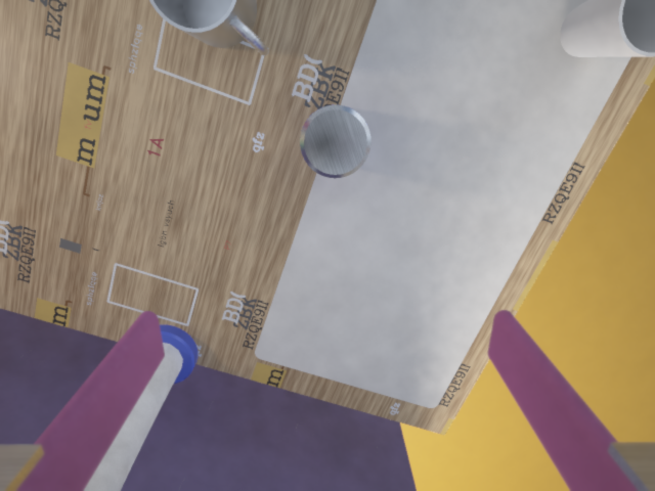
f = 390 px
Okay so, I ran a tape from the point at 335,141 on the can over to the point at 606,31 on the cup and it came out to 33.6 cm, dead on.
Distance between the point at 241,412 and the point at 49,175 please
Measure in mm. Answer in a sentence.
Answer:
Between the point at 241,412 and the point at 49,175, the distance is 600 millimeters.
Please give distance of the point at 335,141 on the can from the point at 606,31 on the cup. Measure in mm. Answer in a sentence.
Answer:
Measured in 3D, the distance from the point at 335,141 on the can to the point at 606,31 on the cup is 336 millimeters.
